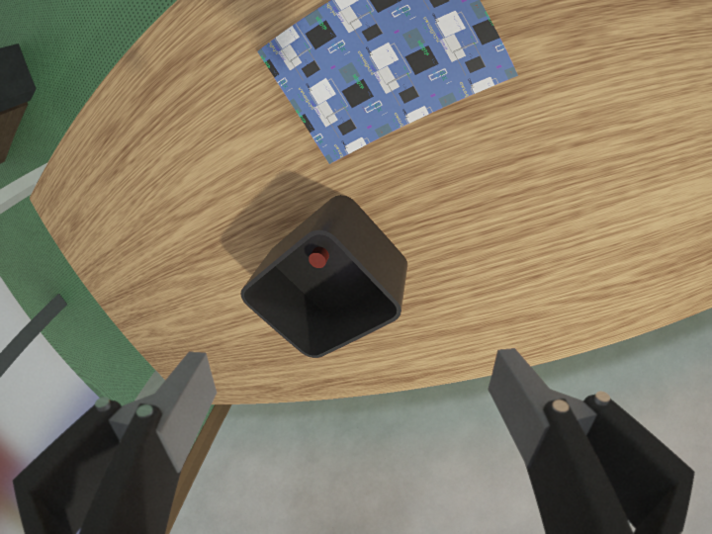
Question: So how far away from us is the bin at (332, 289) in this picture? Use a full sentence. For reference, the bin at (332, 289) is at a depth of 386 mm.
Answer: The camera is separated from the bin at (332, 289) by 386 mm.

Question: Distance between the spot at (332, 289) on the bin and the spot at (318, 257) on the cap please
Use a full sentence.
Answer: The distance from the spot at (332, 289) on the bin to the spot at (318, 257) on the cap is 52 mm.

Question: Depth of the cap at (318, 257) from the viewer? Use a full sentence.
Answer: In camera coordinates, the cap at (318, 257) has a depth of 350 mm.

